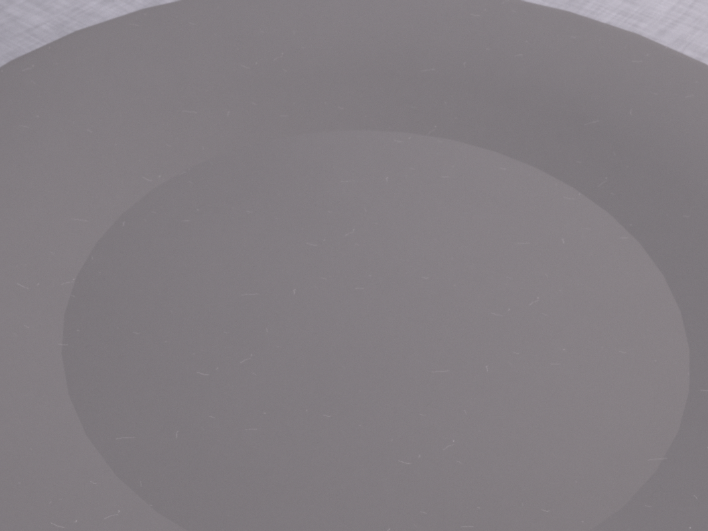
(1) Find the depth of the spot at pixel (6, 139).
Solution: 314 millimeters.
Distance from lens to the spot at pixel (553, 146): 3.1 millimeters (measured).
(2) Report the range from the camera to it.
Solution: About 336 millimeters, going by the photo. Is 3.1 millimeters a typo?
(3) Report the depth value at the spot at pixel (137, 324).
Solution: 281 millimeters.
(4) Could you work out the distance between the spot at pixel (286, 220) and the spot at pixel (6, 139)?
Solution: 80 millimeters.
